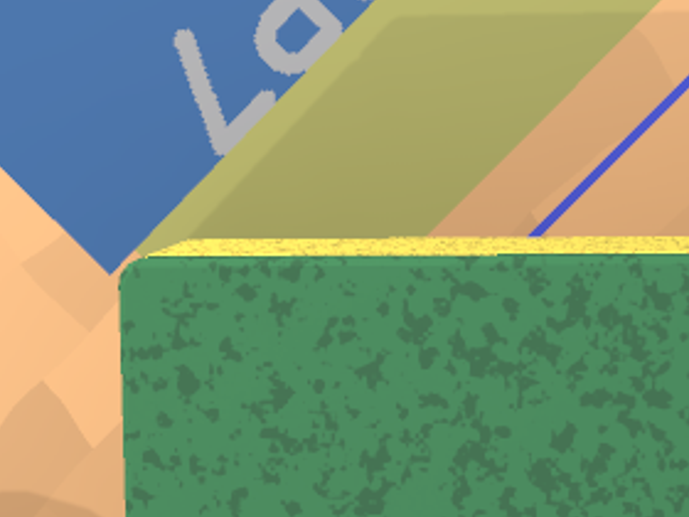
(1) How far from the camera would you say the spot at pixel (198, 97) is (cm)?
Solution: 26.8 cm
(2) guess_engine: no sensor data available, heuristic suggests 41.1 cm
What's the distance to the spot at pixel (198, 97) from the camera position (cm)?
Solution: 26.8 cm
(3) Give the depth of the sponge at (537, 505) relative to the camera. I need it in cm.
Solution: 22.8 cm
